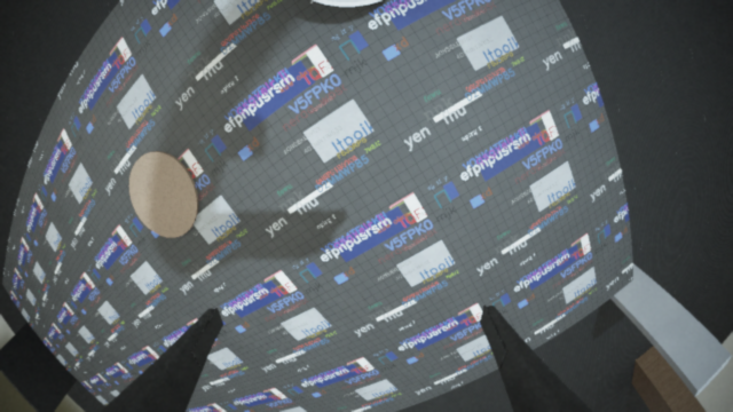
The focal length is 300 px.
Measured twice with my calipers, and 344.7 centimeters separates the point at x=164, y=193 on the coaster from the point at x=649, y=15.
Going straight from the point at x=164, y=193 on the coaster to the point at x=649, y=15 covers 344.7 centimeters.
